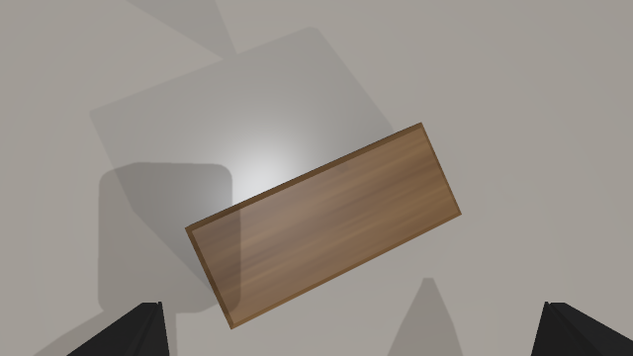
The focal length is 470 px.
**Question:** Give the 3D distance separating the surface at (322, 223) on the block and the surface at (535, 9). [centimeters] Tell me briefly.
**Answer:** Estimated: 11.1 centimeters.

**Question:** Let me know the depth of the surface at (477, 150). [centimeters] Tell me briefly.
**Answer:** Approximately 15.7 centimeters.

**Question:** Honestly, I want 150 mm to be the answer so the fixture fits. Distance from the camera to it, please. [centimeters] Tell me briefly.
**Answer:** Depth: 15.7 centimeters.

